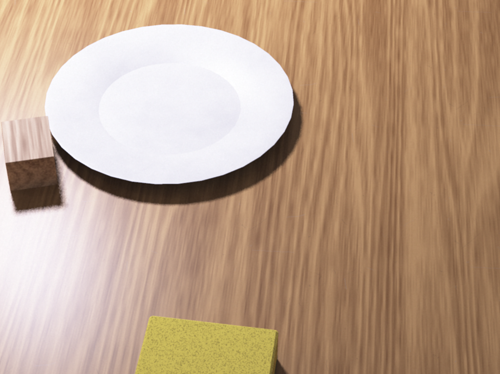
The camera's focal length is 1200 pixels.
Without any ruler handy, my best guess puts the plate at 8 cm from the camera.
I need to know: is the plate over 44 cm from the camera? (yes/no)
Yes
